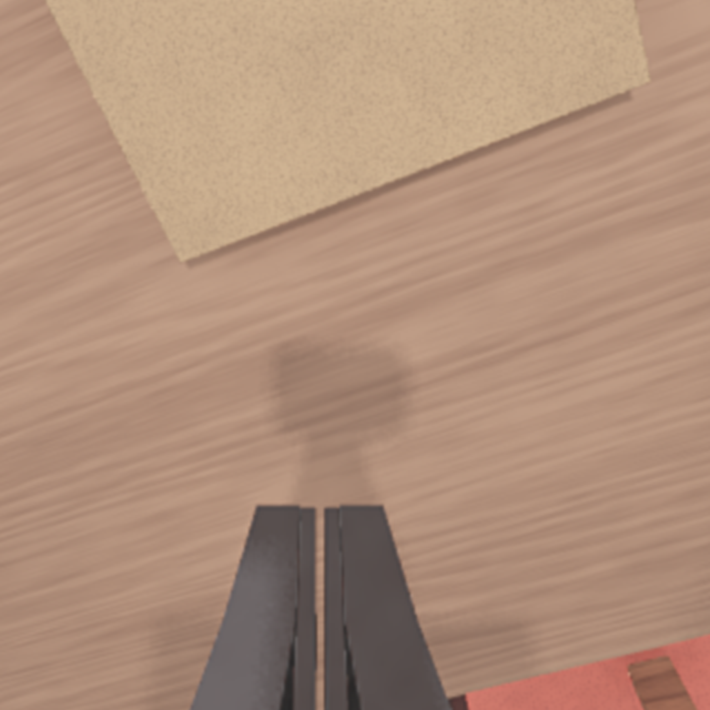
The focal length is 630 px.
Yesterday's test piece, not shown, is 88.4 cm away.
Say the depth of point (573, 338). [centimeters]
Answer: I'd say 37.9cm.
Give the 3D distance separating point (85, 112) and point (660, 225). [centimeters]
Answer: Around 30.9cm, point to point.
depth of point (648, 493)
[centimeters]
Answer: Its depth is about 43.7cm.
